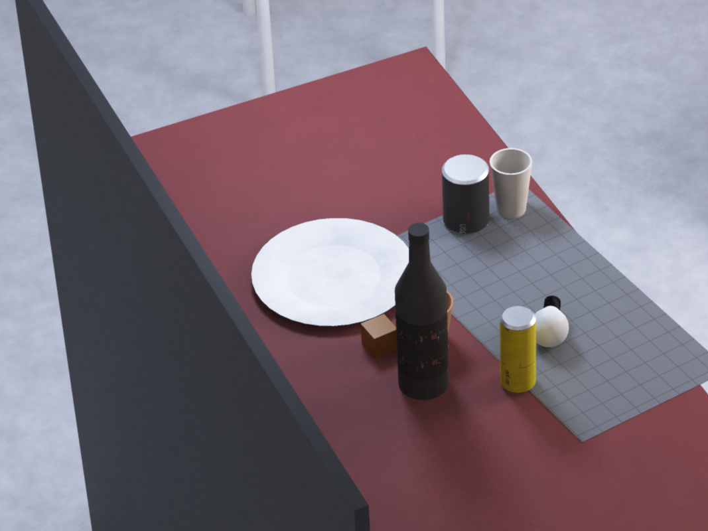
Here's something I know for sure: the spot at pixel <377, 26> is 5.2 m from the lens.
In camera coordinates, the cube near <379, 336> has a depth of 3.4 m.
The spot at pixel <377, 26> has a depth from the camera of 5.2 m.
